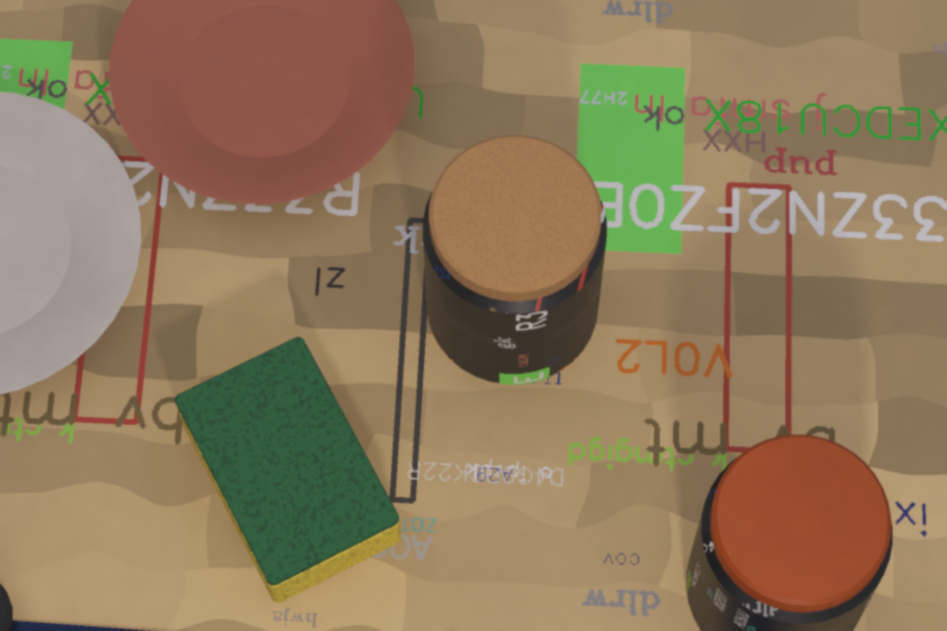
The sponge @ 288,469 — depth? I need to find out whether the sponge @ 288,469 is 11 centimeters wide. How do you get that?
True span ≈ 7.3 cm
Opposite edges: (222, 502), (354, 434)
Span in the image = √((354 − 222)² + (502 − 434)²) = 148 px
Focal length ≈ 2500 px
Distance = focal length × true span / span in the image = 2500 × 7.3 / 148 = 123.3 cm
